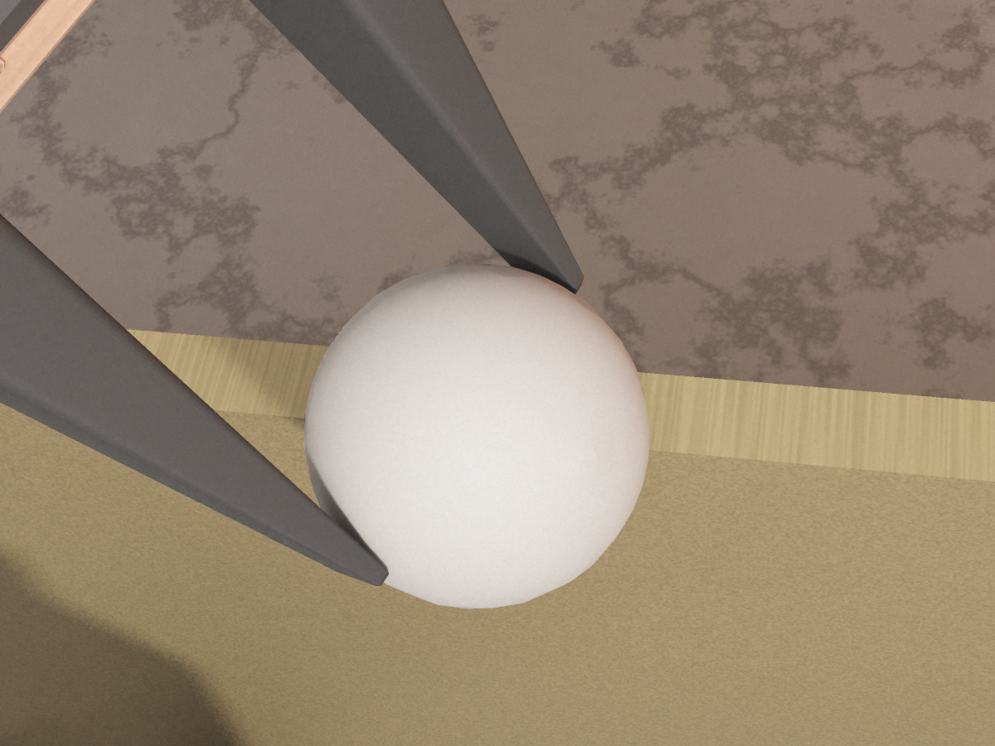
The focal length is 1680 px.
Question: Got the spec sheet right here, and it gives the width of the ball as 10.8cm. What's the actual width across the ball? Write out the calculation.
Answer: Real span ≈ 10.8 cm (as stated)
Answer: 10.8 cm
